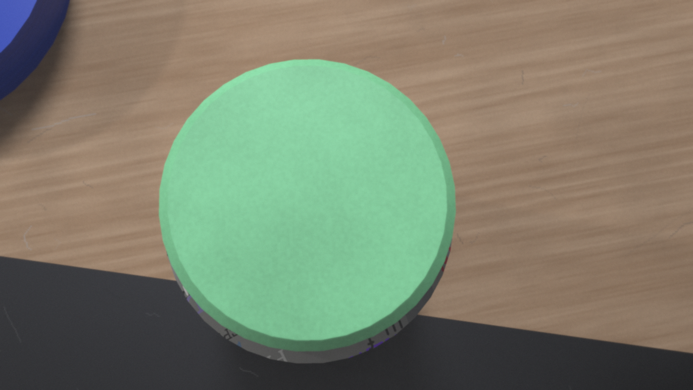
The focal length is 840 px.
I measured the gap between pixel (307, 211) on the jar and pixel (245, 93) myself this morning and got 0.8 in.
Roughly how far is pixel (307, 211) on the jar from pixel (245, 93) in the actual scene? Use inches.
0.8
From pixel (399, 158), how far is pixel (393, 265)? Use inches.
0.6
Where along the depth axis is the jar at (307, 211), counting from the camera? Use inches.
4.9
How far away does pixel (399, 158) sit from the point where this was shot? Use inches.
4.9
